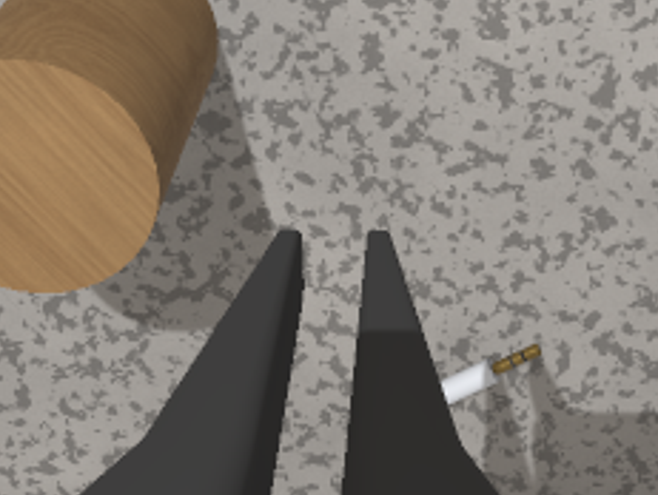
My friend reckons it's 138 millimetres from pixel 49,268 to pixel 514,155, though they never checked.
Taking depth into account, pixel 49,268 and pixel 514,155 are 123 millimetres apart.
